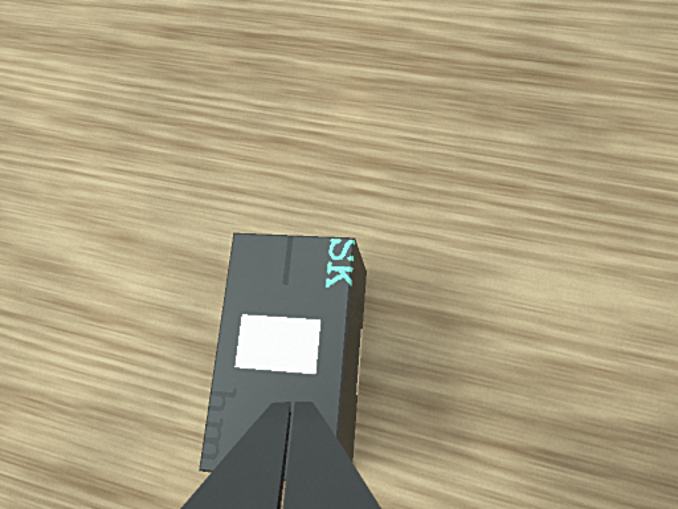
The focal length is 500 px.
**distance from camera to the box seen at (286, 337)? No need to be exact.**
Relative to the camera, the box seen at (286, 337) sits at a depth of 6 inches.

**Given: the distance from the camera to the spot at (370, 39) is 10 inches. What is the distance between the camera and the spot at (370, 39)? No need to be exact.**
Measured from the camera, the spot at (370, 39) is 10 inches away.

